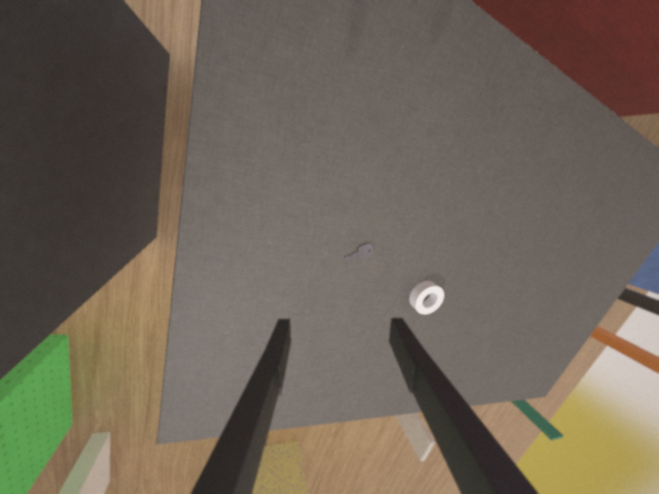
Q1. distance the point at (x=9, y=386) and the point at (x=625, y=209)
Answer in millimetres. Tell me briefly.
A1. I'd say 1960 millimetres.

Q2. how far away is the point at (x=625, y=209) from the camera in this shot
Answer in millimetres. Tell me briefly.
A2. That's 521 millimetres.

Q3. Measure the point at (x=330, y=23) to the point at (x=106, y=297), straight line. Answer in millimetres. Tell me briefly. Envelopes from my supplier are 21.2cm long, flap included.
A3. It comes to 1449 millimetres.

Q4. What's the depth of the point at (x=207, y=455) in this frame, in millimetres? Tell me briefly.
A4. The camera is 1688 millimetres from the point at (x=207, y=455).

